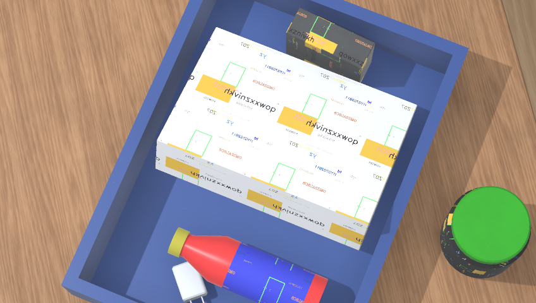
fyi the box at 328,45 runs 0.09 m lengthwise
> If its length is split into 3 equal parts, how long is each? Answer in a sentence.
That would be 0.03 m.
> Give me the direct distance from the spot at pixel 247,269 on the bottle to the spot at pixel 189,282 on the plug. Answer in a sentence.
I get 0.07 m.
